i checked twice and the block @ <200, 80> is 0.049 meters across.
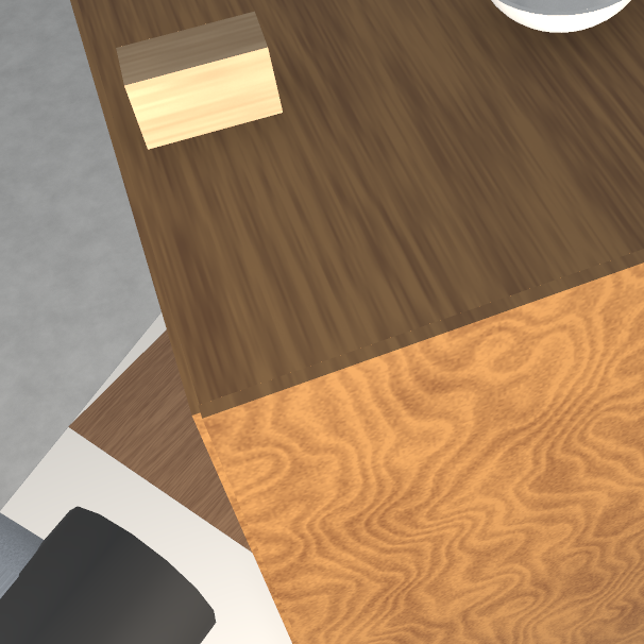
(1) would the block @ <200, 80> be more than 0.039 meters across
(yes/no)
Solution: Yes.
